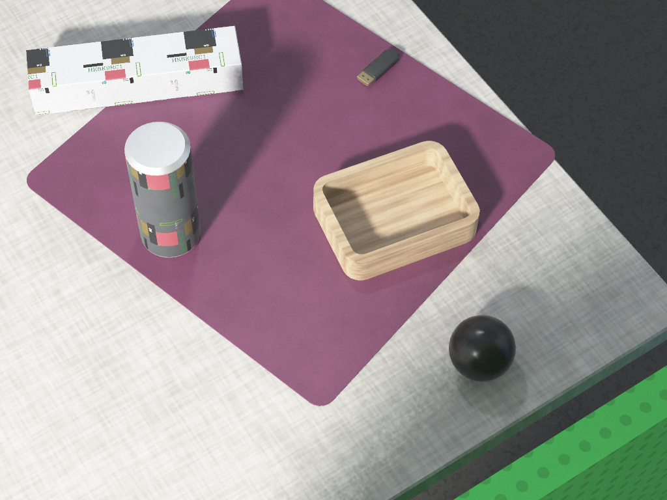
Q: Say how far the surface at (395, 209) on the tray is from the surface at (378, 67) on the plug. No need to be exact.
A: 16 centimetres
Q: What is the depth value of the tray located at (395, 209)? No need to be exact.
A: 124 centimetres
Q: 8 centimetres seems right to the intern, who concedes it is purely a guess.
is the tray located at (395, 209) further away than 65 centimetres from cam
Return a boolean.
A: True
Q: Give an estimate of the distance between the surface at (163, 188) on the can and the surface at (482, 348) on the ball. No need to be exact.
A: 29 centimetres
